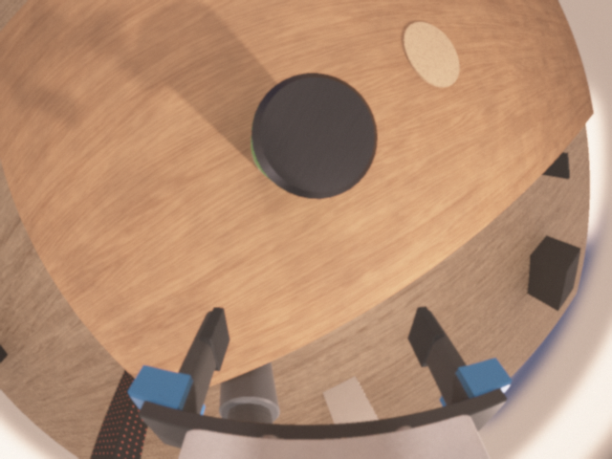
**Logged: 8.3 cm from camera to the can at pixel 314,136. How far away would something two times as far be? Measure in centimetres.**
16.6 cm

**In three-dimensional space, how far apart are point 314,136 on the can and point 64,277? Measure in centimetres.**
approximately 24.3 cm

